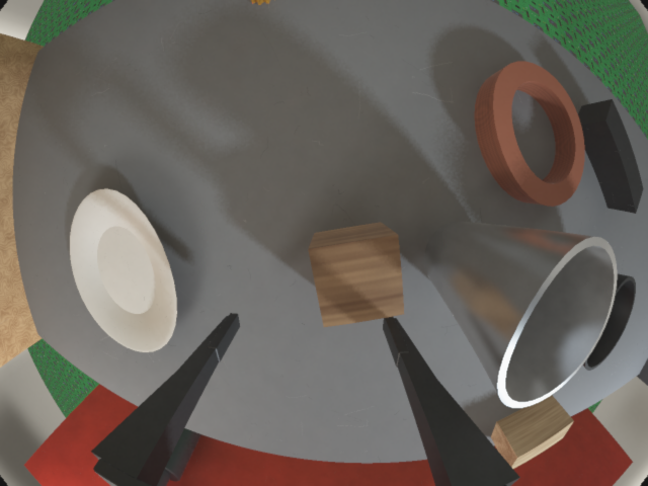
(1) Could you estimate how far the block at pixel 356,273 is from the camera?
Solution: ~11.7 cm
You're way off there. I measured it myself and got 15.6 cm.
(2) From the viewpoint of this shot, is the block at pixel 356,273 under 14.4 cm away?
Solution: no
